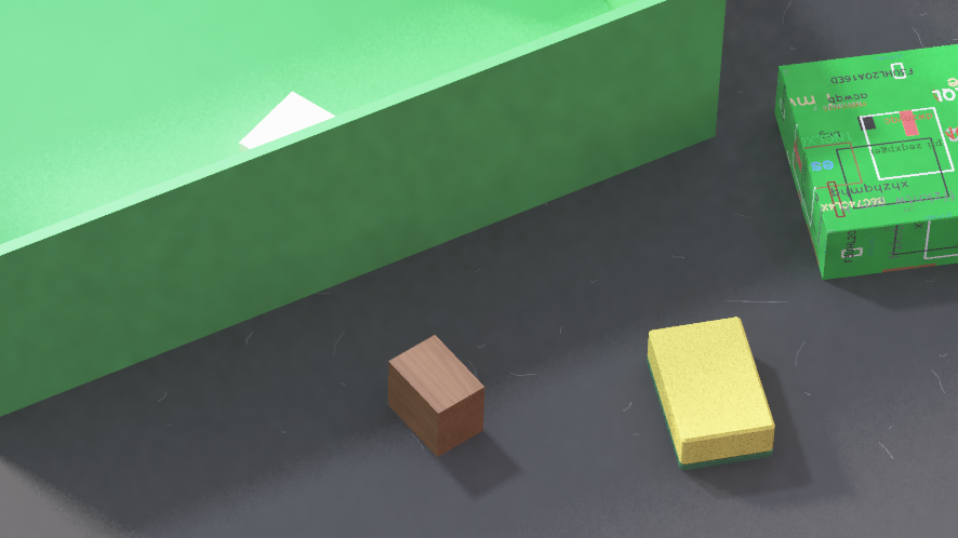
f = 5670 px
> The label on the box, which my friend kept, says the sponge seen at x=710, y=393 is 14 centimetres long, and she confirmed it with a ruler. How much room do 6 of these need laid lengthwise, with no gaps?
84 centimetres
